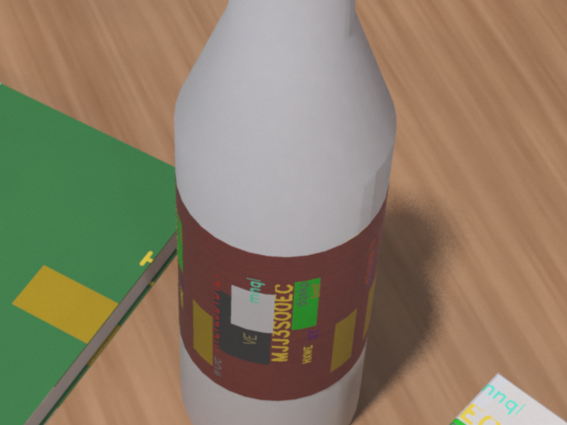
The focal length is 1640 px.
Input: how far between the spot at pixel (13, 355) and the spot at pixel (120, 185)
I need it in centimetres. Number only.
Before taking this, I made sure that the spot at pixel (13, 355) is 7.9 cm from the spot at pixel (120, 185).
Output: 7.9
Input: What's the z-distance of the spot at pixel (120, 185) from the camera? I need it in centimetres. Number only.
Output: 58.4
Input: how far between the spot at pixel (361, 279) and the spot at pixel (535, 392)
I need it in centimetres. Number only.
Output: 11.2
